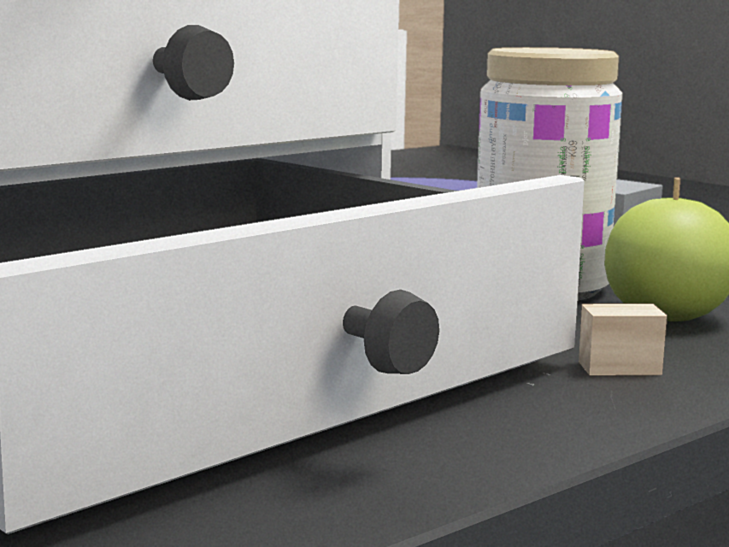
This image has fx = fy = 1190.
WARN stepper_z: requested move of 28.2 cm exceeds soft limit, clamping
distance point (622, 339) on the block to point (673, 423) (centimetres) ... 5.9
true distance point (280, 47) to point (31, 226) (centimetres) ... 13.8
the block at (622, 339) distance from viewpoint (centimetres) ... 48.6
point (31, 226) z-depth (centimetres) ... 52.5
